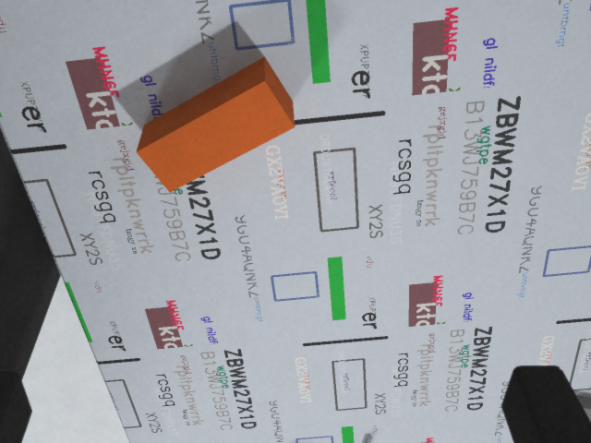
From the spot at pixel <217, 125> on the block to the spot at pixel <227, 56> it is 3.6 cm.
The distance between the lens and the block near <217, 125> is 31.1 cm.
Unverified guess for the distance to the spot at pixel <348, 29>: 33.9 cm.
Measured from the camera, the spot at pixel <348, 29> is 31.4 cm away.
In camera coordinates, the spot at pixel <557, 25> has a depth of 31.8 cm.
